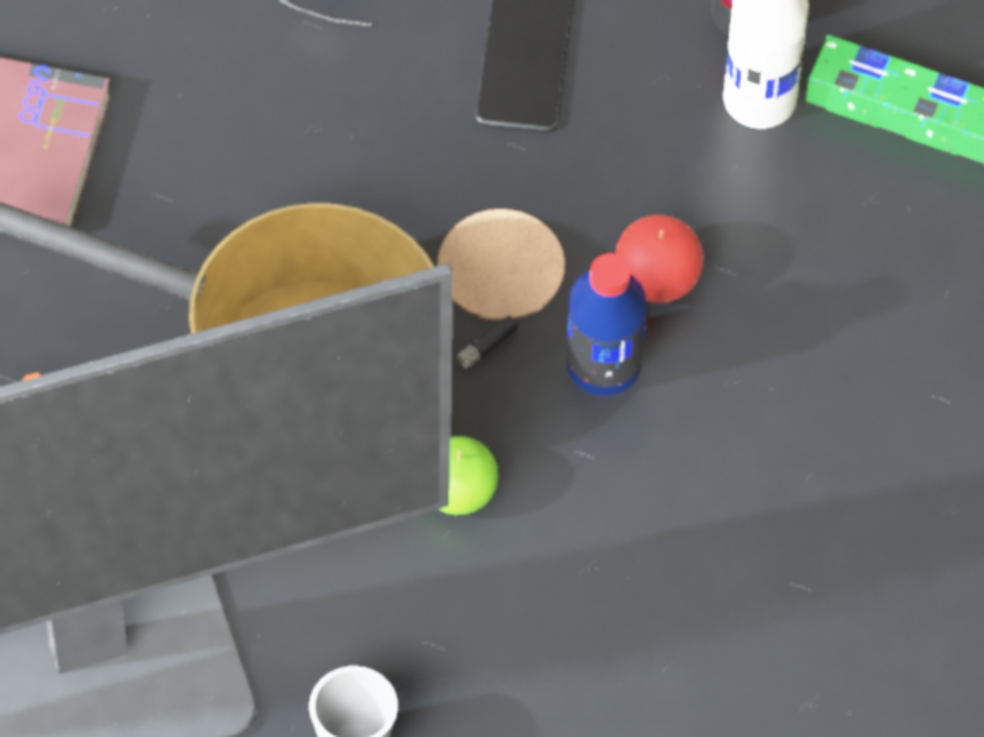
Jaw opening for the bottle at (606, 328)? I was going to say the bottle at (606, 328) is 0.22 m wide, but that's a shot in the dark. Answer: 0.06 m.
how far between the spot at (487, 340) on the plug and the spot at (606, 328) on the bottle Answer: 0.14 m.
